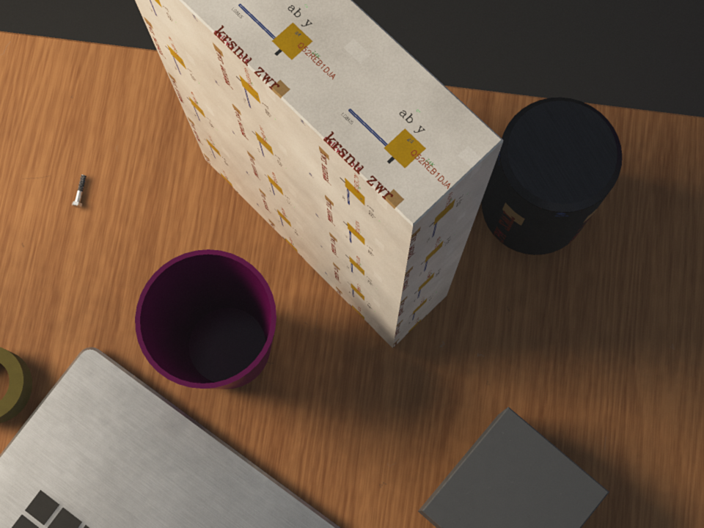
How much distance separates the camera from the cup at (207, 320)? 70.2 centimeters
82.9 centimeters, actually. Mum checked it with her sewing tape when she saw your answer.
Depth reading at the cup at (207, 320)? 82.9 centimeters
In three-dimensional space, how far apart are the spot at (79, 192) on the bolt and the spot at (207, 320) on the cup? 15.6 centimeters
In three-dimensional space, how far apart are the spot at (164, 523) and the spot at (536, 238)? 36 centimeters
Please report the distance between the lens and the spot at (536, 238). 79.3 centimeters
